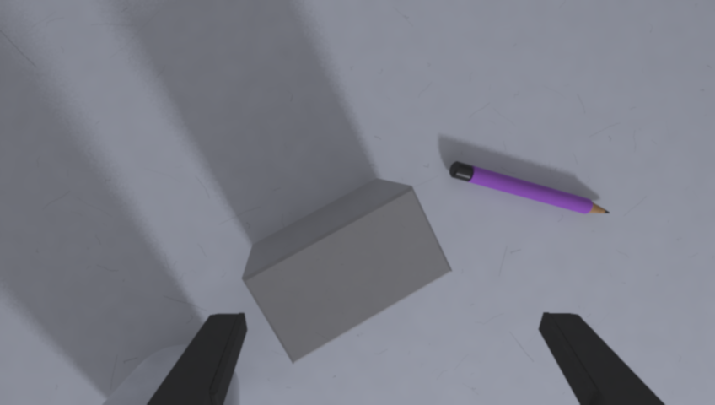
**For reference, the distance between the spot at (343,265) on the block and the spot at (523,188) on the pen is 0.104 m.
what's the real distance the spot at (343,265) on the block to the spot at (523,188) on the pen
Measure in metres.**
The 3D distance between the spot at (343,265) on the block and the spot at (523,188) on the pen comes to 0.104 m.

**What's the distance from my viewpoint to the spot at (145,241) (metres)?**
The depth of the spot at (145,241) is 0.162 m.

